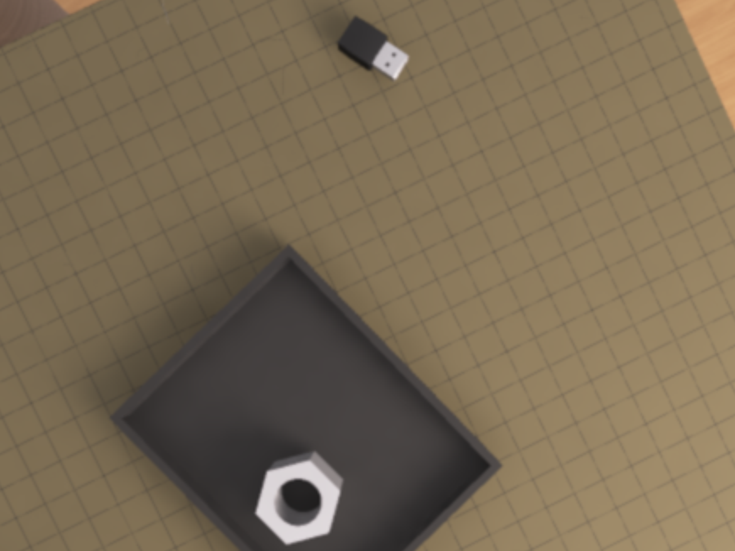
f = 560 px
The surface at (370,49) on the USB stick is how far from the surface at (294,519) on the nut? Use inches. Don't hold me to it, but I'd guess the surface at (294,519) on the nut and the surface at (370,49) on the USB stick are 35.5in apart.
8.3
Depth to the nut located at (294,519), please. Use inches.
9.3
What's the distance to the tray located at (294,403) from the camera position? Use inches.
9.9
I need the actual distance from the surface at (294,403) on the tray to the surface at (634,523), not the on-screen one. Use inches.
6.6
